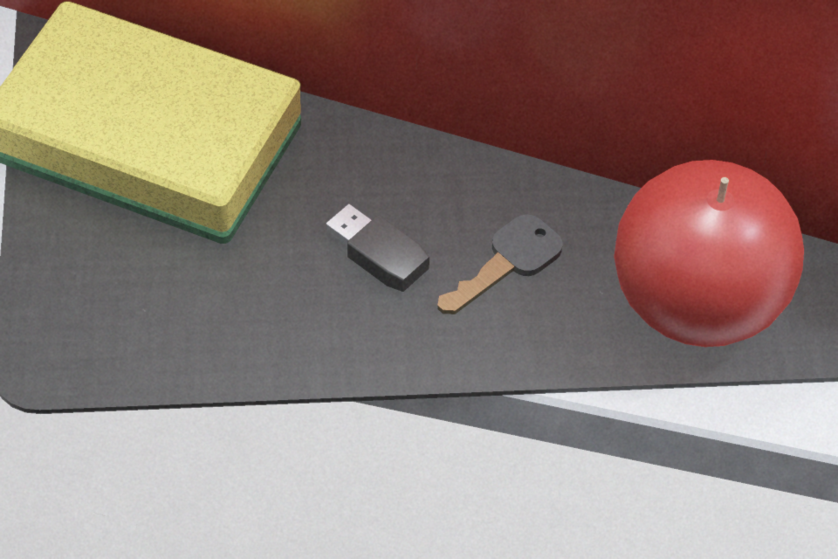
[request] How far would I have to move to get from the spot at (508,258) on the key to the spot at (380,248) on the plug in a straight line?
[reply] Approx. 1.8 inches
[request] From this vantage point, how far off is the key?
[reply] Approx. 29.1 inches
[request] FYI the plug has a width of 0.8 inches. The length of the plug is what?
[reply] Approx. 1.7 inches
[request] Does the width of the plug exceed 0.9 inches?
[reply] Nope
